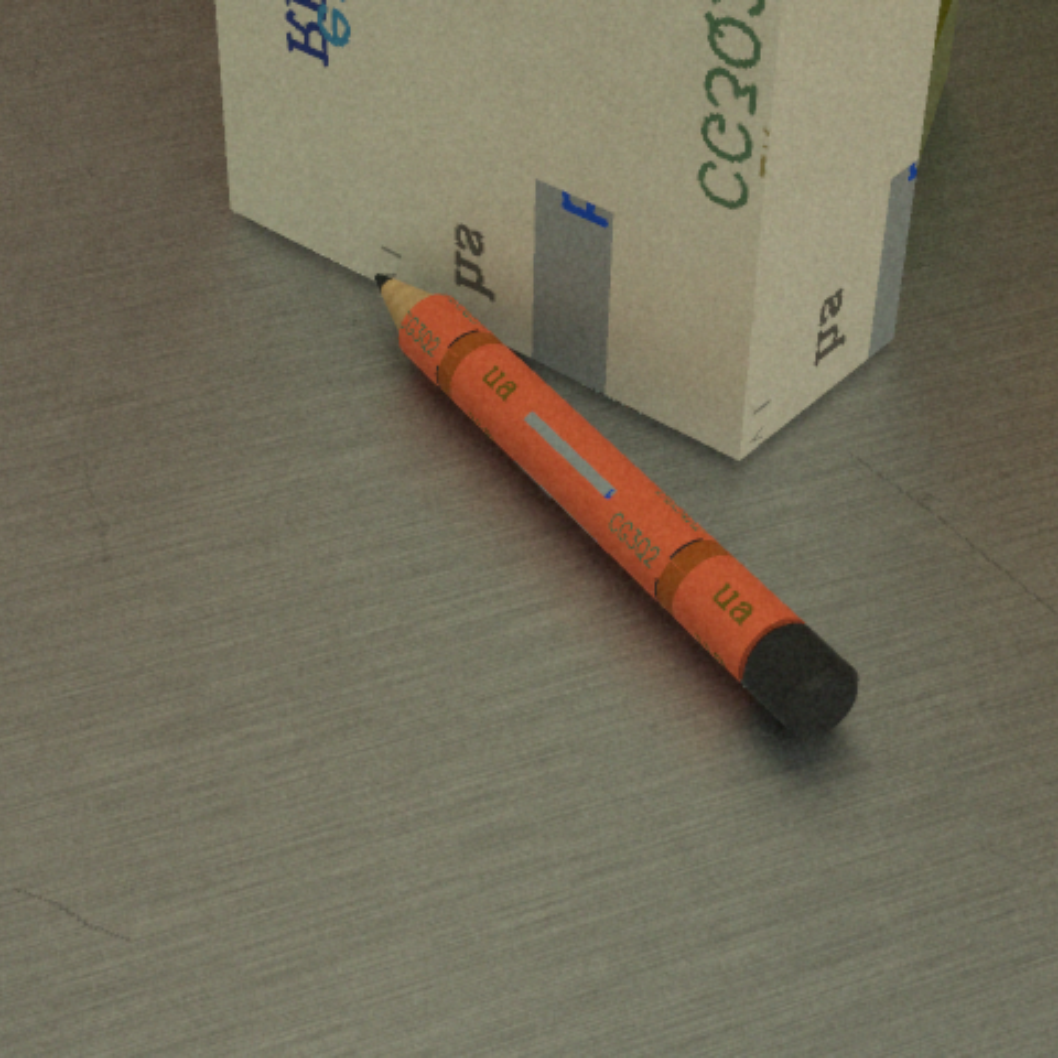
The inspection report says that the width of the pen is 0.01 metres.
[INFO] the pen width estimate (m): 0.01
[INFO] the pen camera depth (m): 0.299
